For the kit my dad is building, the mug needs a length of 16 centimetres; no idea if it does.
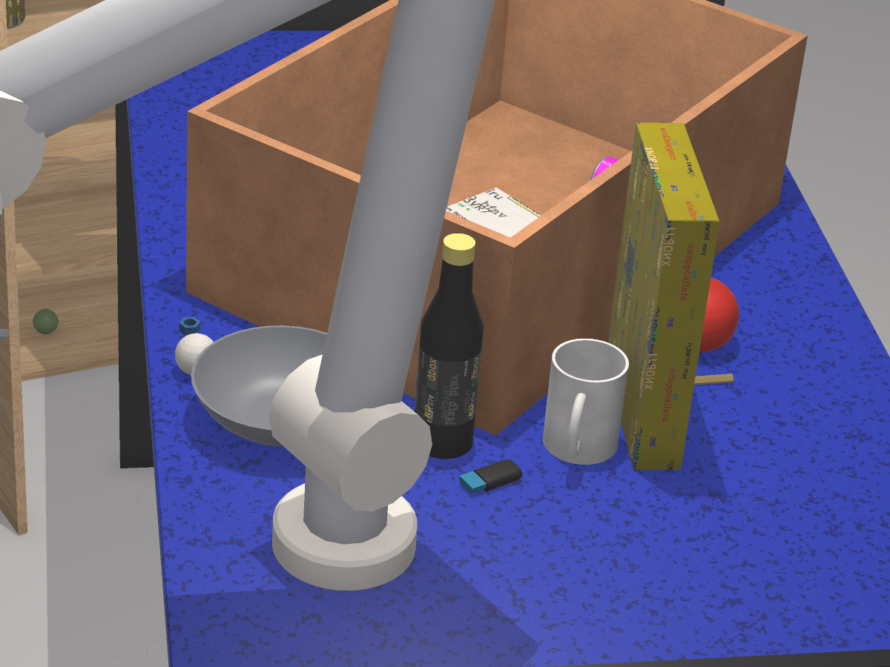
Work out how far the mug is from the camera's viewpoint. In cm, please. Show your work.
True size ≈ 12.3 cm
Opposite edges: (577, 463), (593, 339)
Apparent size = √((593 - 577)² + (463 - 339)²) = 125 px
Focal length ≈ 2310 px
Distance = focal length · true size / apparent size = 2310 · 12.3 / 125 = 227.3 cm
